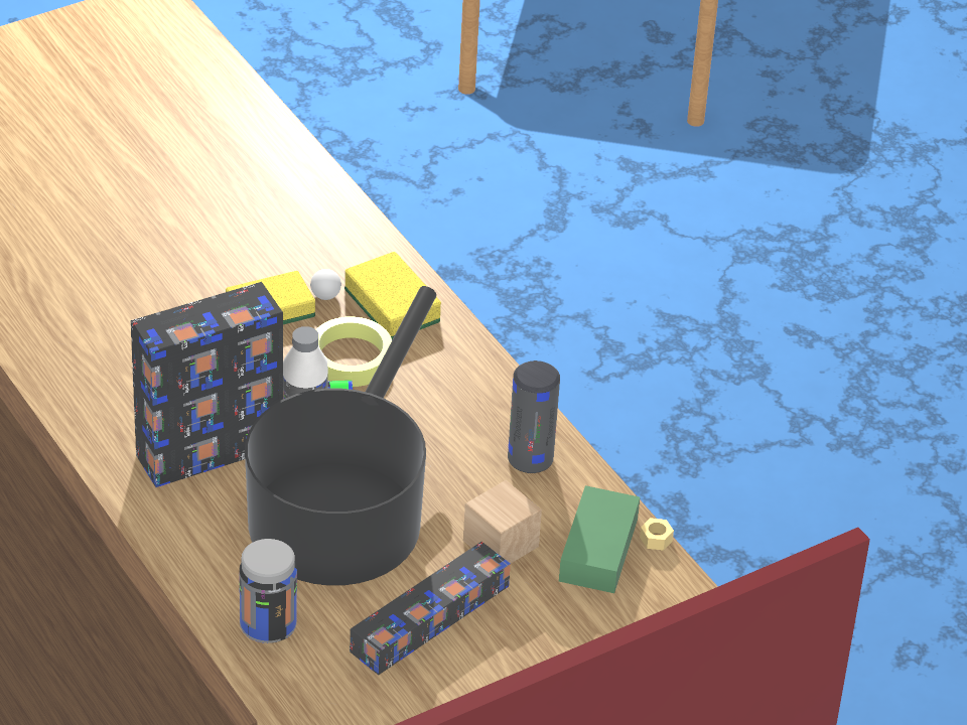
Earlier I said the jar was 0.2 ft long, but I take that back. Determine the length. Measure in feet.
about 0.4 ft
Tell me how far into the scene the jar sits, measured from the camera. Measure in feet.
about 11 ft
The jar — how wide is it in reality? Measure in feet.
about 0.2 ft
